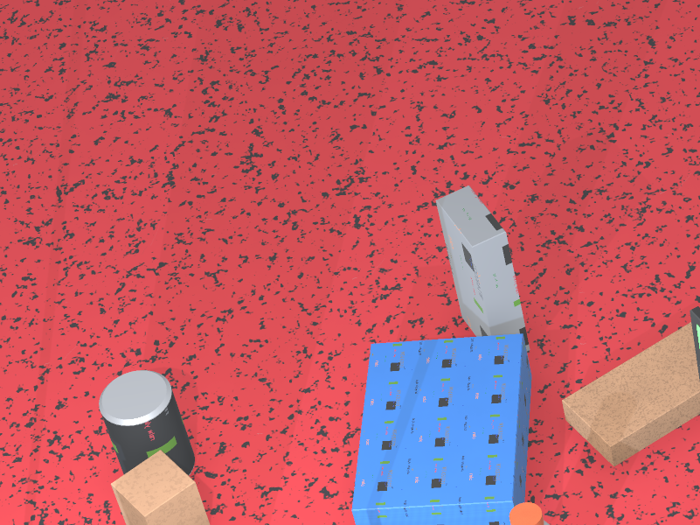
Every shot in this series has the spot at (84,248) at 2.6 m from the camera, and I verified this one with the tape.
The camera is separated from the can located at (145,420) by 2.28 m.
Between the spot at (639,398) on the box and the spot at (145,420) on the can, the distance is 0.42 m.
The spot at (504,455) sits 2.23 m from the camera.
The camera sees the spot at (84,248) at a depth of 2.6 m.
